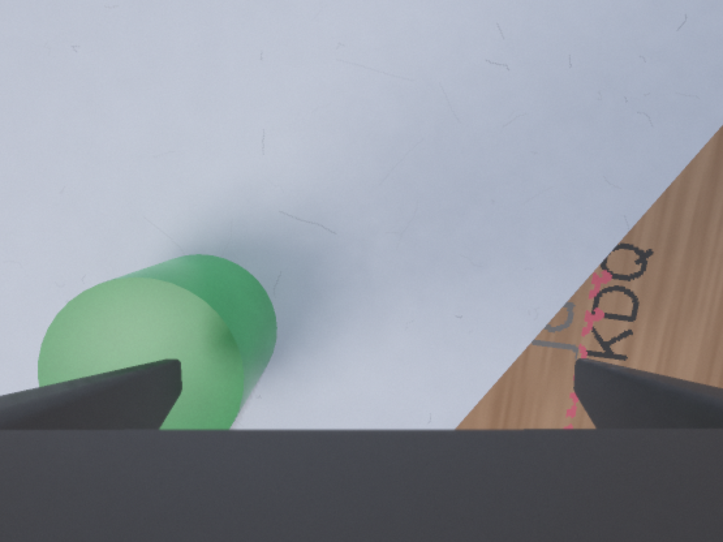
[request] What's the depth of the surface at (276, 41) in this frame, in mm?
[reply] approx. 168 mm
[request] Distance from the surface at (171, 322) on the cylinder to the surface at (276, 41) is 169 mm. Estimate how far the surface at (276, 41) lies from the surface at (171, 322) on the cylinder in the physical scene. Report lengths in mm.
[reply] 169 mm
